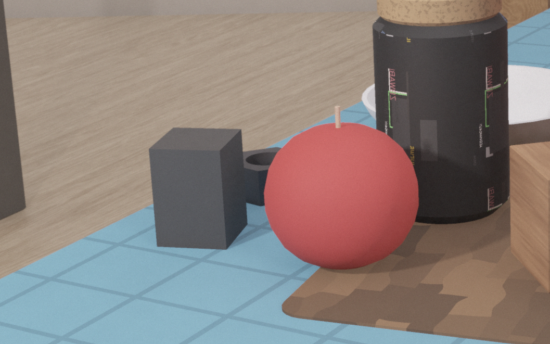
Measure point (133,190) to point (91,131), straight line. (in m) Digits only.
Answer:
0.438
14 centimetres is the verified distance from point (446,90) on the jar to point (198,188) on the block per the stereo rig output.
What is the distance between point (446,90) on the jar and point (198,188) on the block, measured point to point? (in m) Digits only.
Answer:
0.14
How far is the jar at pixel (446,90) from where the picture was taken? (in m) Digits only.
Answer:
0.816
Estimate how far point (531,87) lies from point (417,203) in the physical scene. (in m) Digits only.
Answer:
0.27
